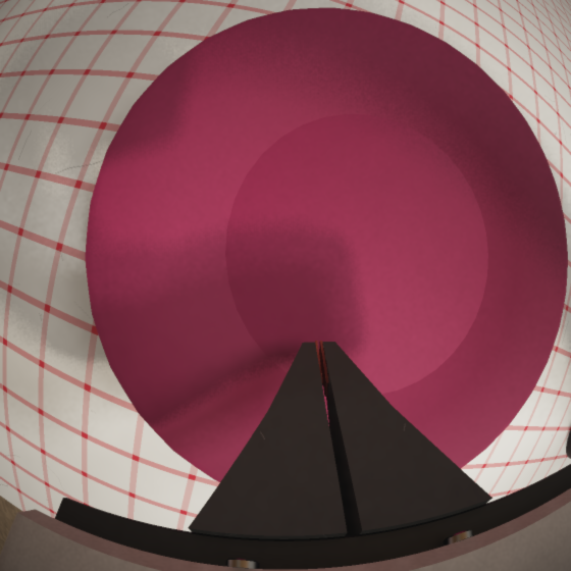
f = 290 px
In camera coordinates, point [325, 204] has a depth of 0.1m.
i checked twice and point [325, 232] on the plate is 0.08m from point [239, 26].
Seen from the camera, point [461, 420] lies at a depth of 0.1m.
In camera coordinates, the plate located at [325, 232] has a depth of 0.1m.
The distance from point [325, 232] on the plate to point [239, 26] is 0.08m.
